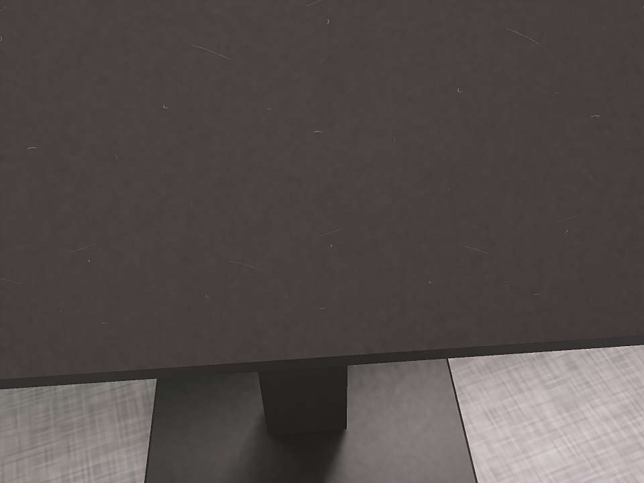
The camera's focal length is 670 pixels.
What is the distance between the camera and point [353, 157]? 28 centimetres
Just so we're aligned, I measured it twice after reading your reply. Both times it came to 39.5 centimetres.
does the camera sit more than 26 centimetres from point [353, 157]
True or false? True
